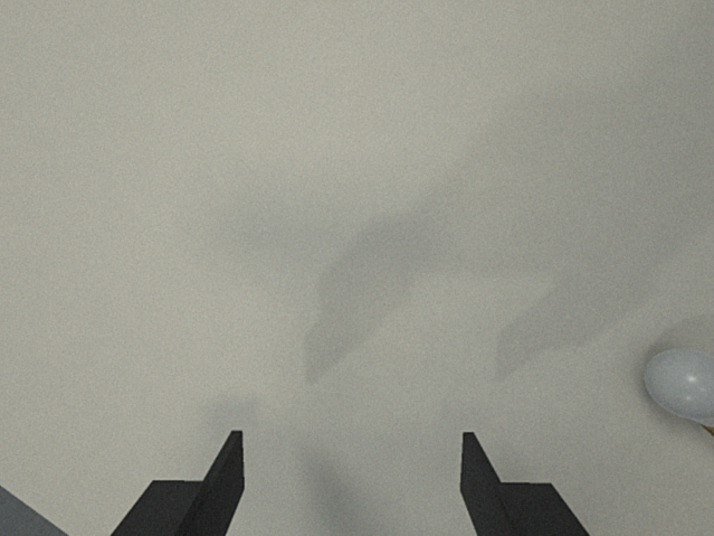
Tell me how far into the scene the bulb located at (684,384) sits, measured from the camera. 13.6 centimeters
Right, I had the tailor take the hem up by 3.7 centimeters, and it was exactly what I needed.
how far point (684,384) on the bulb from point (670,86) 11.5 centimeters
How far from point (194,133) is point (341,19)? 7 centimeters
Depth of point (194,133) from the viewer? 13.6 centimeters
